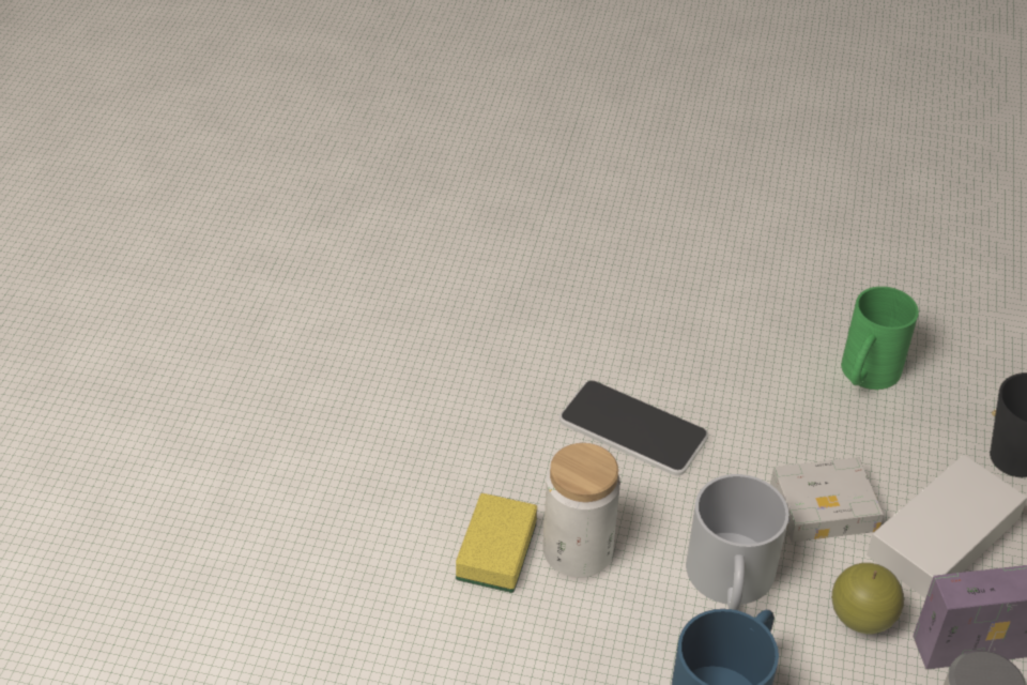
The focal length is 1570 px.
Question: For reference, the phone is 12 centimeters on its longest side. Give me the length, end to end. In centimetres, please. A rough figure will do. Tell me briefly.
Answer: No need to estimate: it's 12 centimeters.

